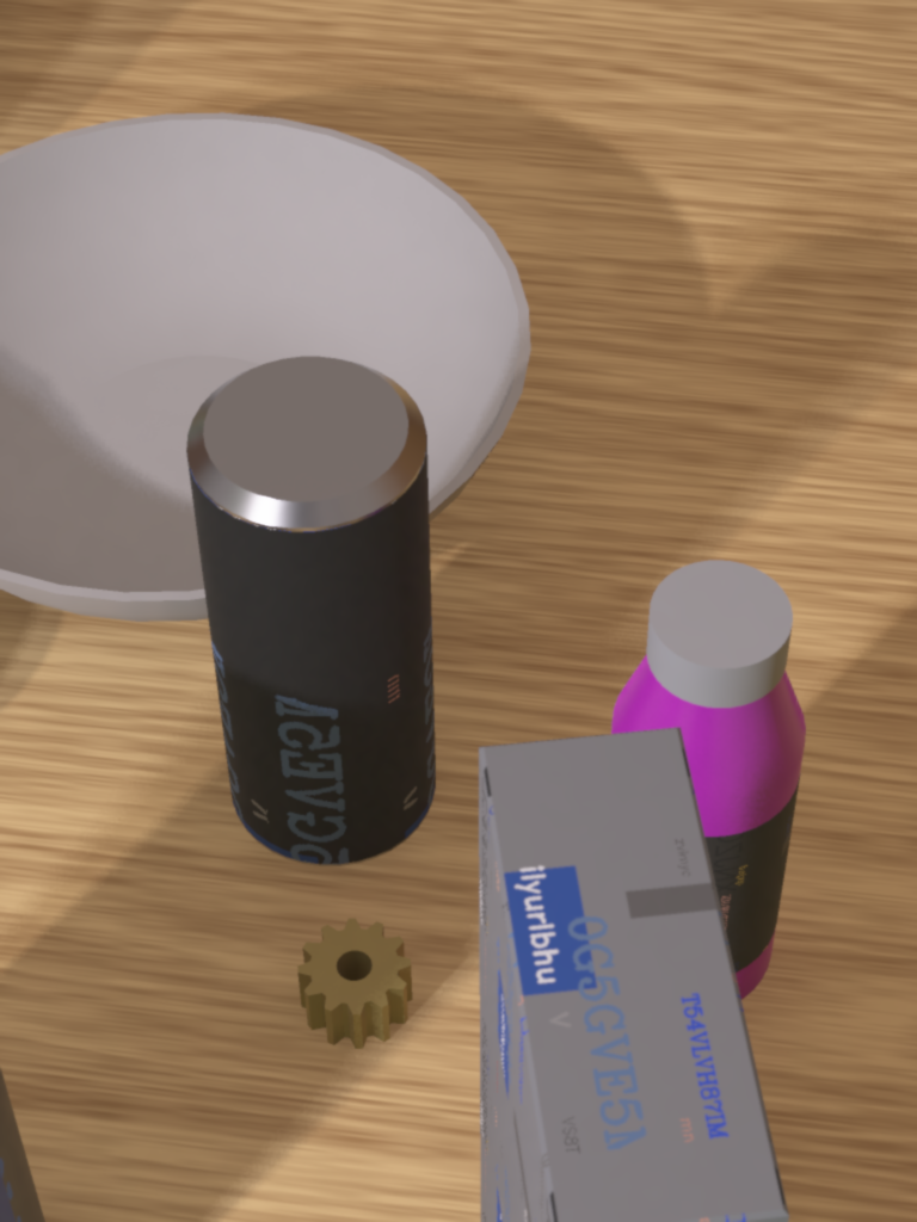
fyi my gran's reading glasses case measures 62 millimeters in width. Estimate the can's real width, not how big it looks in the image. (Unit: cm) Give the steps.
Distance from the camera: about 57.9 cm
Edge pixels: (208, 615), (431, 607)
Span in the image = sqrt((431 - 208)^2 + (615 - 607)^2) = 223 px
Focal length: about 2500 px
Real span = distance from the camera * span in the image / focal length = 57.9 * 223 / 2500 = 5.2 cm
